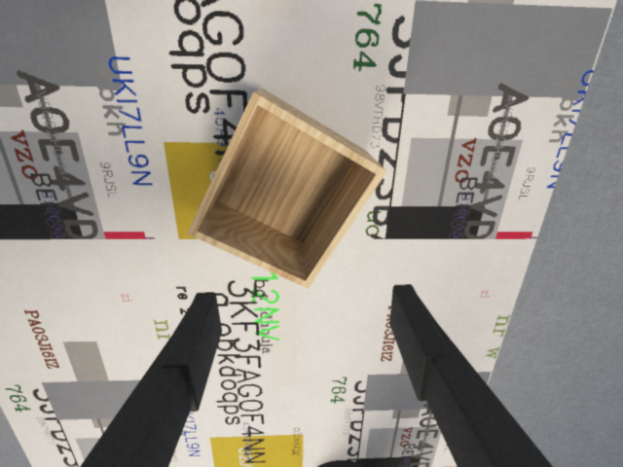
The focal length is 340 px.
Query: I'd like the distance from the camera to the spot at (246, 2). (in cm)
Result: ~23.4 centimetres
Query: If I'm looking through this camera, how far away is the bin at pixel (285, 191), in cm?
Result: ~29 centimetres
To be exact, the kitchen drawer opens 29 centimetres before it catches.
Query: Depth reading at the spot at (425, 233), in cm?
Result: ~31.7 centimetres
